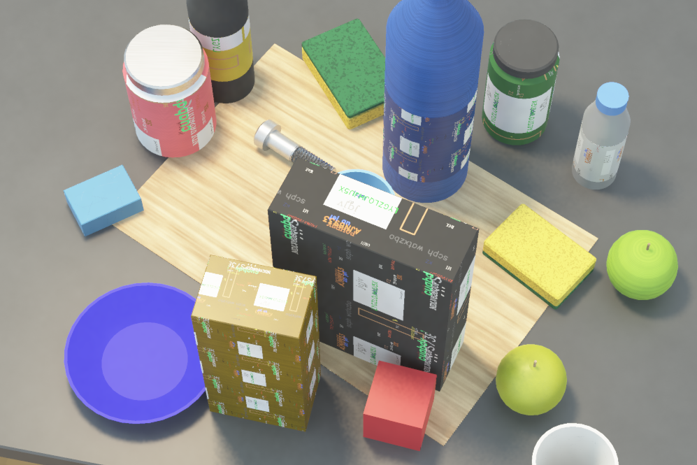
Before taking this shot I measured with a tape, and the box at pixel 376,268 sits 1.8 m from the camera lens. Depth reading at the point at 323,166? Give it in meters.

The depth is 2.14 m.

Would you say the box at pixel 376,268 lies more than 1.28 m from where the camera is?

Yes

